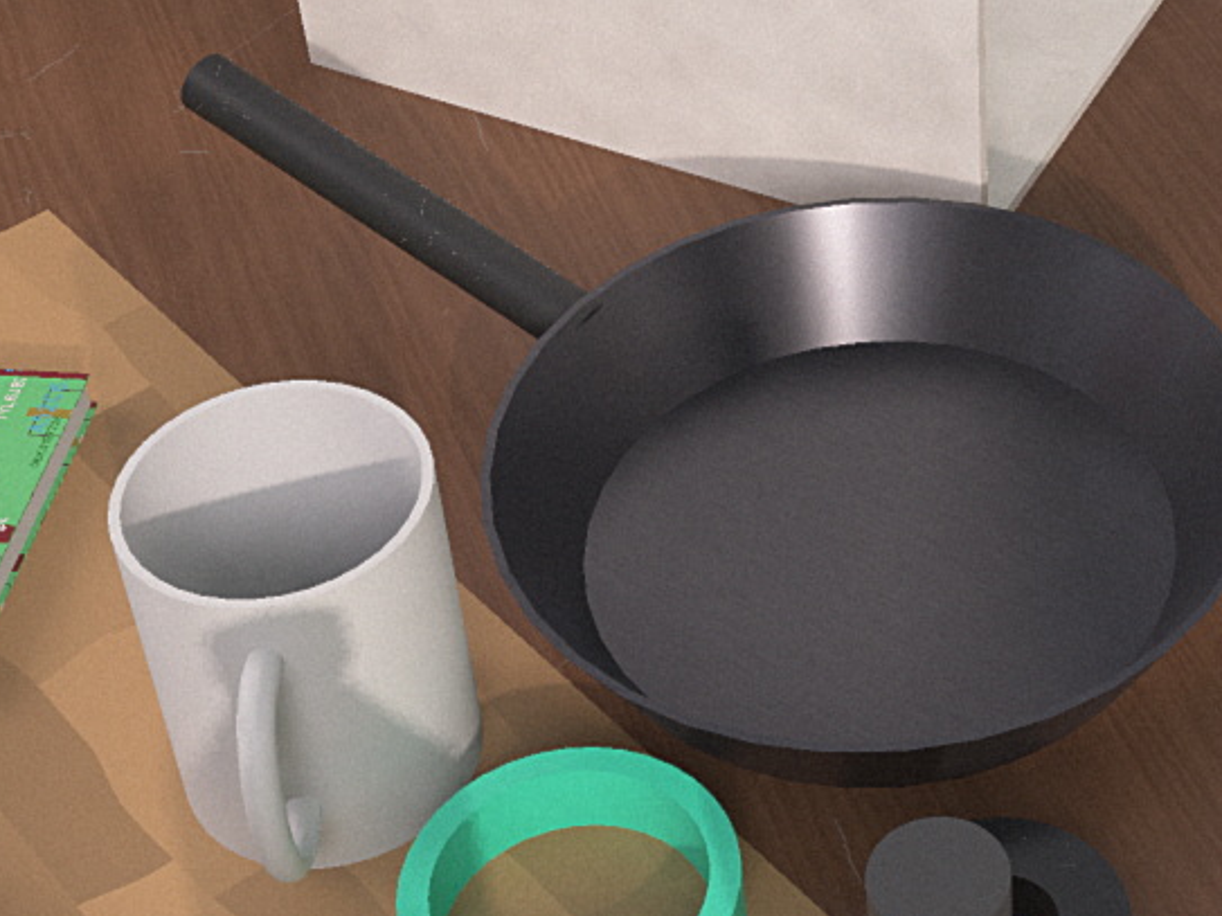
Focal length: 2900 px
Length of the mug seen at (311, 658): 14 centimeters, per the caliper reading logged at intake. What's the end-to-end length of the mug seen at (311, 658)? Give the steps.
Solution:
Actual span ≈ 14.0 cm (given)
There's nothing to calculate: the length is 14.0 cm.
